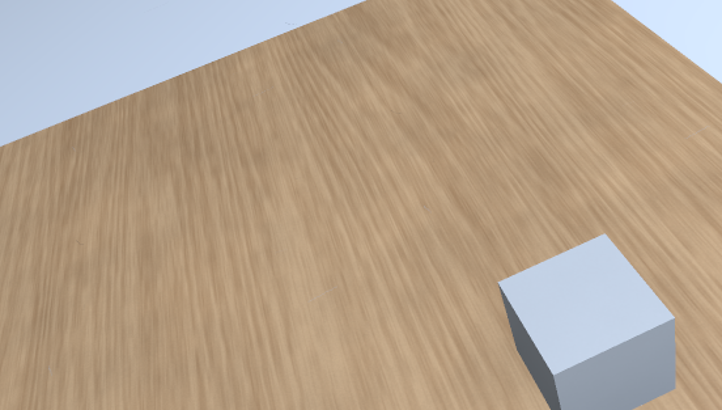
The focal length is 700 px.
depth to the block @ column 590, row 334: 19.4cm
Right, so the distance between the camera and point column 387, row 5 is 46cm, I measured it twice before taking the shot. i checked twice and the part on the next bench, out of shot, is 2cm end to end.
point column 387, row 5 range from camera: 46cm
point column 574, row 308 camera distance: 20.3cm
